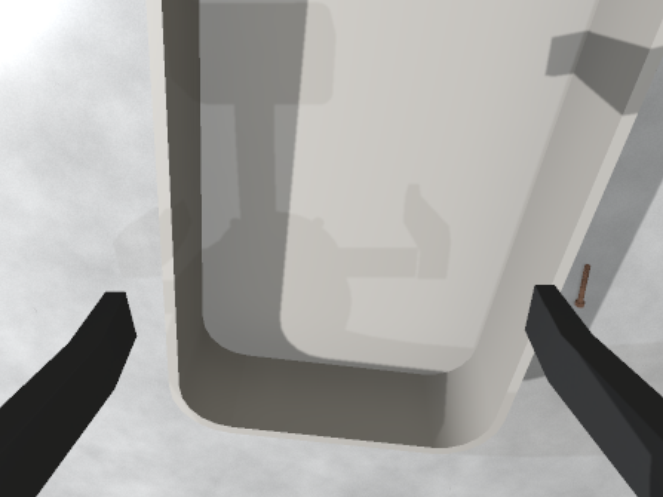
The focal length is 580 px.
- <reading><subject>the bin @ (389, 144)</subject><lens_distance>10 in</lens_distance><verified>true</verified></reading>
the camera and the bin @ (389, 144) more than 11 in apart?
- no
